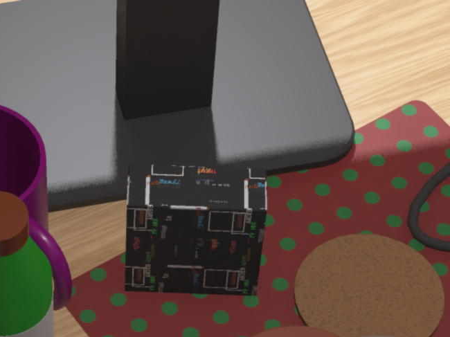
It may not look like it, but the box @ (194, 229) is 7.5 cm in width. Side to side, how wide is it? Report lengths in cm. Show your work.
Real size ≈ 7.5 cm (as stated)
No estimate is needed, so the answer is 7.5 cm.
